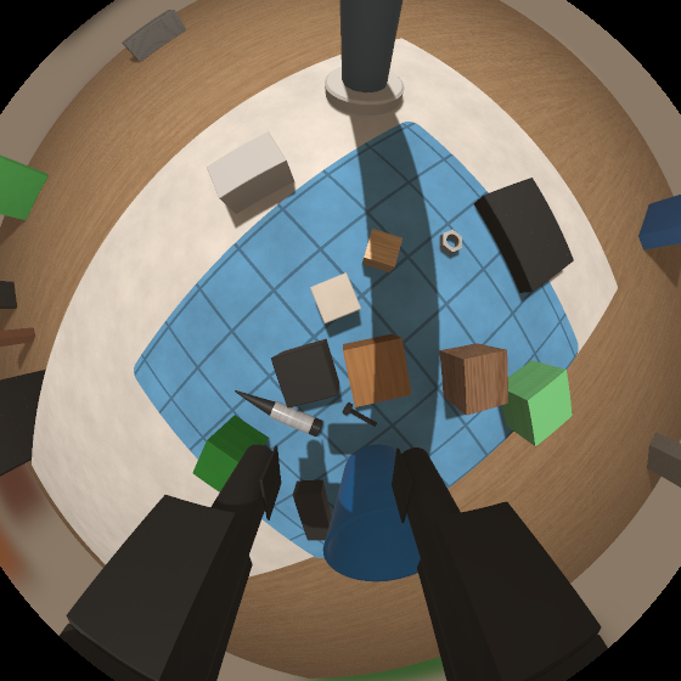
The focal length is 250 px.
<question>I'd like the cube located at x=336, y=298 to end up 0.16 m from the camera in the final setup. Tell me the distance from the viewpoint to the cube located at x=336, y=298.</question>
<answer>0.19 m</answer>
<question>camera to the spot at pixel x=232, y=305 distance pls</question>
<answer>0.22 m</answer>
